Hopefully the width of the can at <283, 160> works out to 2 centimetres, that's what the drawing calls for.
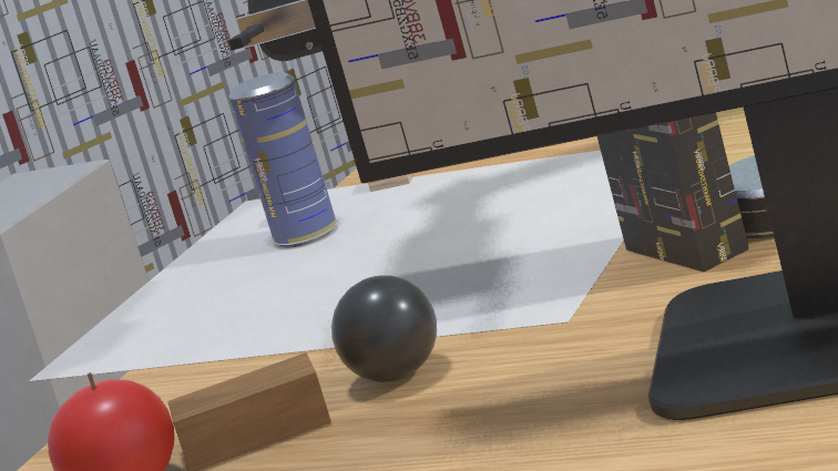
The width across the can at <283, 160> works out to 5 centimetres.
